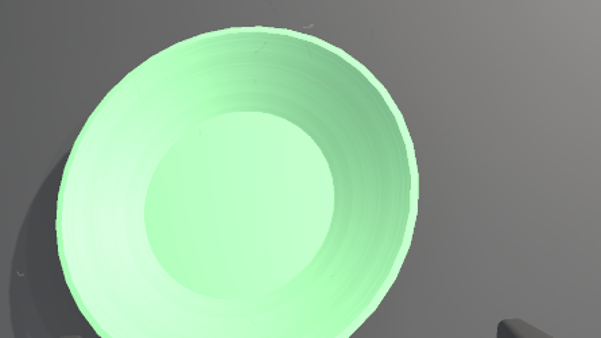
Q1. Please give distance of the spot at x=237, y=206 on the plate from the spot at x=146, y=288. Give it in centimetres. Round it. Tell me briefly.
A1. Just about 6 cm.

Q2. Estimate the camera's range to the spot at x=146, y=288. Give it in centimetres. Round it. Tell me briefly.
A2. Maybe 25 cm.

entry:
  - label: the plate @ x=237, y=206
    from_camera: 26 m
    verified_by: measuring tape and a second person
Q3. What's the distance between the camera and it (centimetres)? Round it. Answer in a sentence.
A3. I think there's been a mix-up: it looks like 26 cm, not 26 m.

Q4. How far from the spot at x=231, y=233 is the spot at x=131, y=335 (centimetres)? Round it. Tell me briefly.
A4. Around 6 cm.

